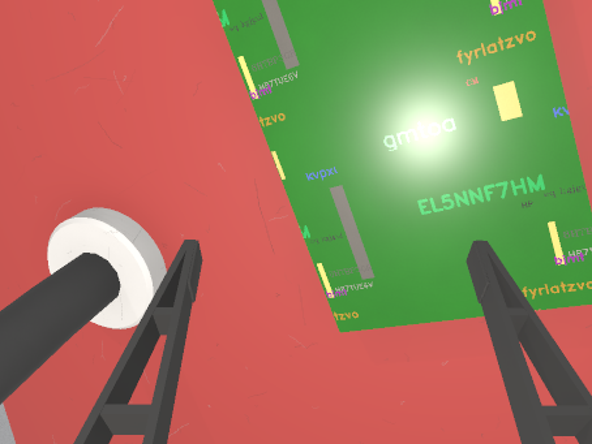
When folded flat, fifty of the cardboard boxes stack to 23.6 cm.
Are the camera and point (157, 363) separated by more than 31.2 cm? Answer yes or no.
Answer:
Yes
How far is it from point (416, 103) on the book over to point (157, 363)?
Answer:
That's roughly 29.1 cm.
